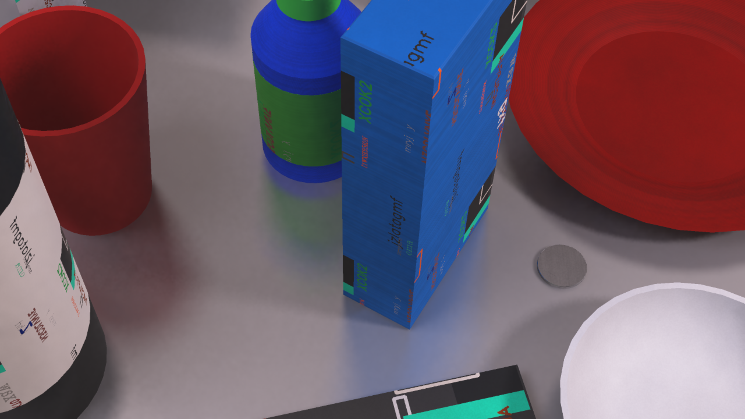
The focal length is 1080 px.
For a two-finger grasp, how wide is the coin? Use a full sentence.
For the coin, the width is 0.025 m.
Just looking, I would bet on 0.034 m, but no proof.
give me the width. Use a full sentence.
In reality, the coin is 0.025 m wide.
